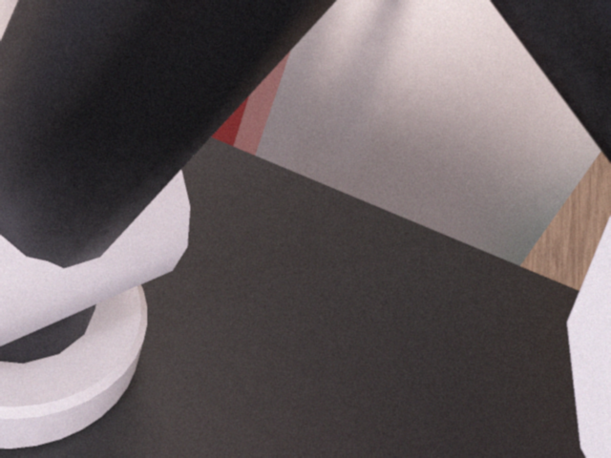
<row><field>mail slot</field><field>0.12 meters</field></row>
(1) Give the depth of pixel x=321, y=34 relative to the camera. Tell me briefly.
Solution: It's about 2.162 meters away.
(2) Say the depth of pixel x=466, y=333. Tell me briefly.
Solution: Roughly 0.572 meters.
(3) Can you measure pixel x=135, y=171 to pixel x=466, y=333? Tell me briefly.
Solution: 0.342 meters
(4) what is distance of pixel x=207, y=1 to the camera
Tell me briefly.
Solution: Approximately 0.211 meters.
